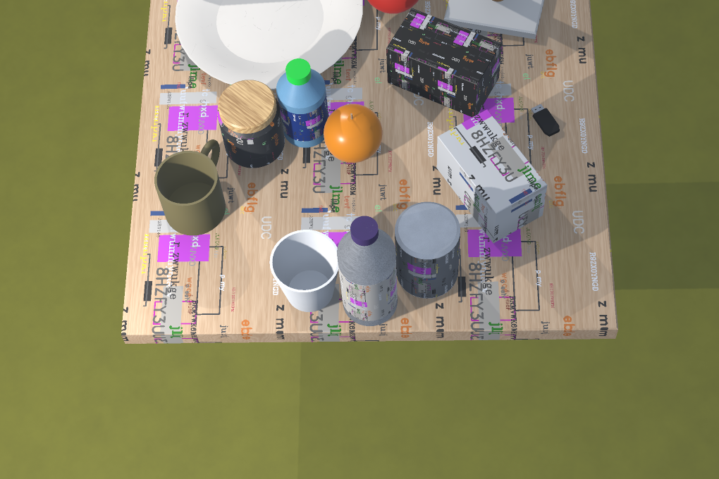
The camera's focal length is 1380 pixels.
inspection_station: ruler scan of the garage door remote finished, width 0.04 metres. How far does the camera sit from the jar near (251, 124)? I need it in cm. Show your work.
Real size ≈ 7.4 cm
Edge pixels: (221, 130), (280, 116)
Size in pixels = sqrt((280 - 221)^2 + (130 - 116)^2) = 61 px
Depth = focal length * real size / size in pixels = 1380 * 7.4 / 61 = 167.4 cm
